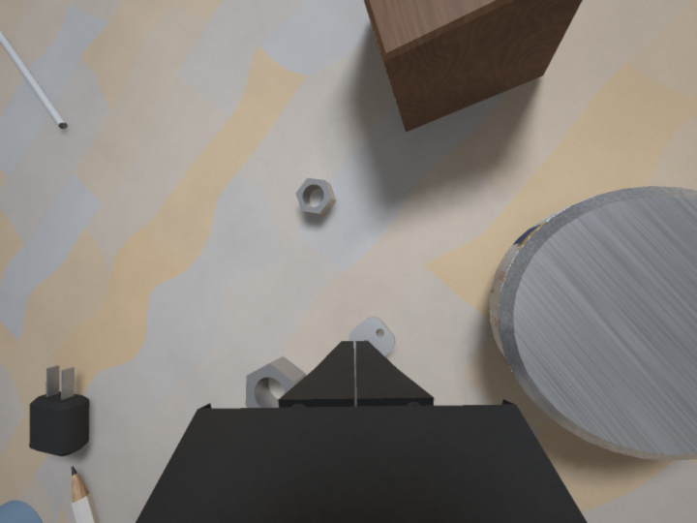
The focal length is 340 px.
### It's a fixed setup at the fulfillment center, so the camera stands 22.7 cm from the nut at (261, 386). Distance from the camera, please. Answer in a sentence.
Along the camera's viewing axis, the nut at (261, 386) is 22.7 cm out.

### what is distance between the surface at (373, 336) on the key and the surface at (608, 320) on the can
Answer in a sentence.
From the surface at (373, 336) on the key to the surface at (608, 320) on the can it is 11.8 cm.

